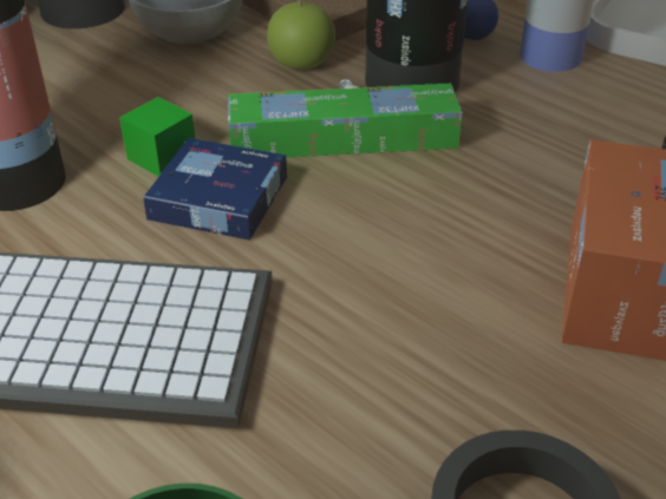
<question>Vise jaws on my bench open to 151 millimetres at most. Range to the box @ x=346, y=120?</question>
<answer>741 millimetres</answer>
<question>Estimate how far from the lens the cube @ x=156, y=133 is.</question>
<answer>713 millimetres</answer>
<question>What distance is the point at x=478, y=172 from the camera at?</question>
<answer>743 millimetres</answer>
